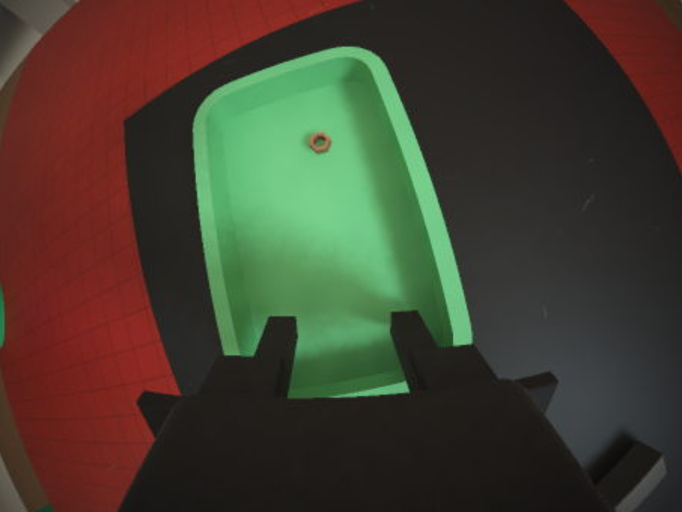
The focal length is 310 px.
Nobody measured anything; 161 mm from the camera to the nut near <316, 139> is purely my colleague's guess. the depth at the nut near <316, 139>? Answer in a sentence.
Seen from the camera, the nut near <316, 139> lies at a depth of 146 mm.

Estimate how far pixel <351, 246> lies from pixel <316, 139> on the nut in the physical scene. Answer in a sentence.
The 3D distance between pixel <316, 139> on the nut and pixel <351, 246> comes to 57 mm.

